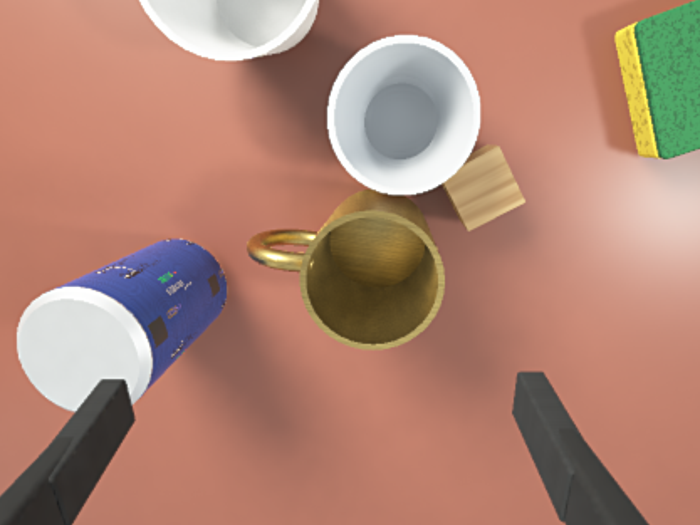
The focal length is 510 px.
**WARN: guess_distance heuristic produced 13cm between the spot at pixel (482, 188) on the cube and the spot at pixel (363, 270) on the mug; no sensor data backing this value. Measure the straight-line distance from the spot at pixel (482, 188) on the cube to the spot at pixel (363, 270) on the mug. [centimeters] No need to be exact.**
They're about 9cm apart.

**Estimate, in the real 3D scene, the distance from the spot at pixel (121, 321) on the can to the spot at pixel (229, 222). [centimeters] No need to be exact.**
The distance is about 12cm.

